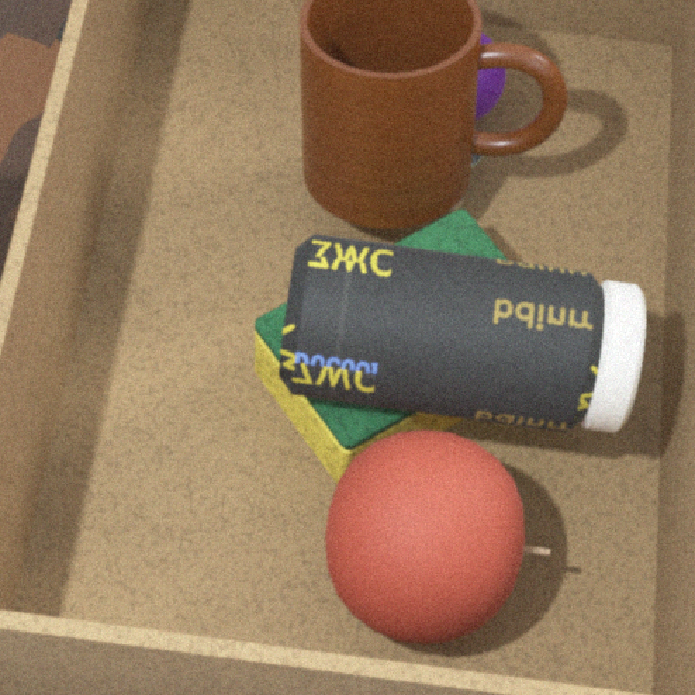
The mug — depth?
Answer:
66.1 cm
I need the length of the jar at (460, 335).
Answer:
13 cm
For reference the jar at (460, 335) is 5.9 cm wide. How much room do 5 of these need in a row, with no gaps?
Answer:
29.5 cm
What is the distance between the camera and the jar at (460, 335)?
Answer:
61 cm
